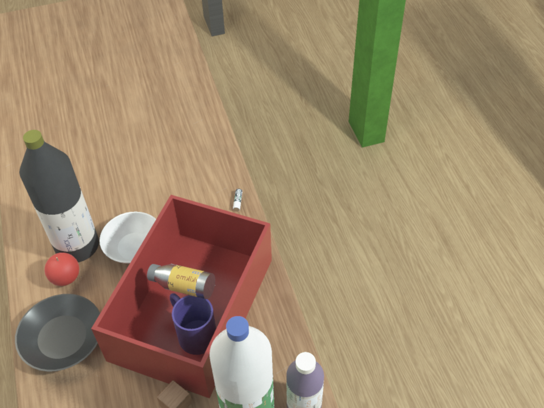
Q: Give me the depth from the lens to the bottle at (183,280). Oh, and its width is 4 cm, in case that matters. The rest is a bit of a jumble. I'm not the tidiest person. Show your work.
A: Real span ~ 4.0 cm, as given
Edge pixels: (177, 292), (184, 267)
Span in the image = sqrt((184 - 177)**2 + (292 - 267)**2) = 26 px
Focal length ~ 710 px
Depth = focal length * real span / span in the image = 710 * 4.0 / 26 = 109.2 cm
